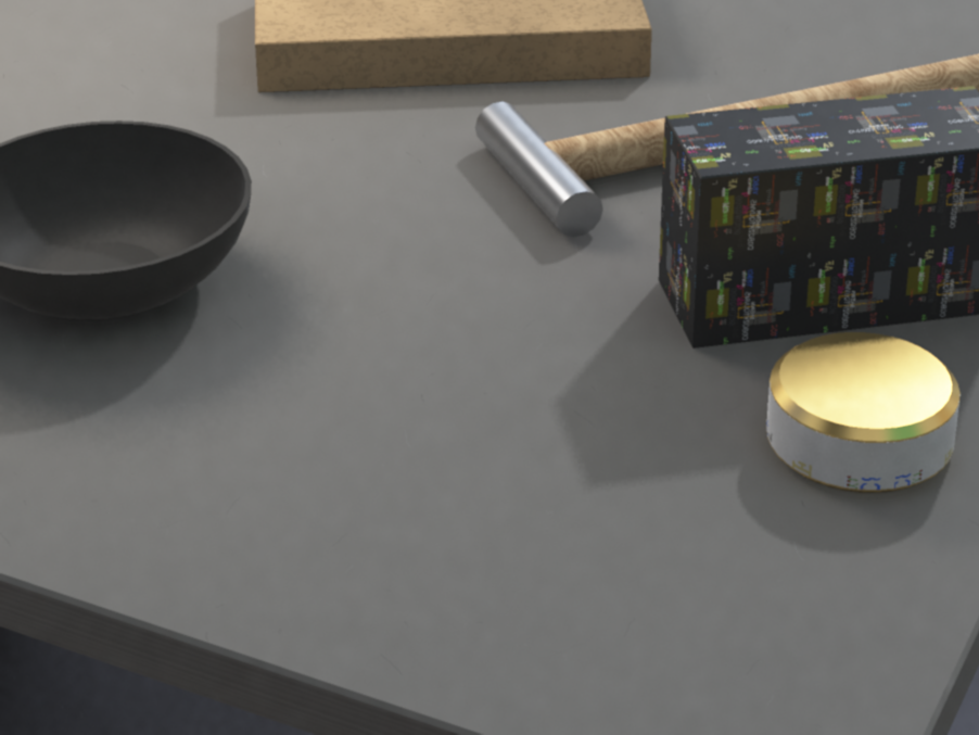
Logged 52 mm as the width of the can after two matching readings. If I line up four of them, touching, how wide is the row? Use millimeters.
208 mm
